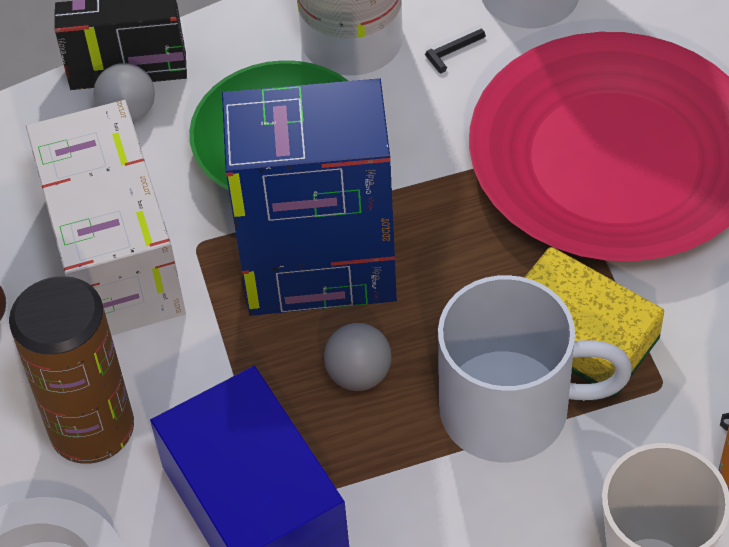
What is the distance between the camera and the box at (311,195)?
1.069 meters.
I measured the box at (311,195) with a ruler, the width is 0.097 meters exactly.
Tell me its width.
0.097 meters.
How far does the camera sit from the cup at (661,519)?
1.049 meters.
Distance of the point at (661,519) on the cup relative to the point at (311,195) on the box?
0.286 meters.
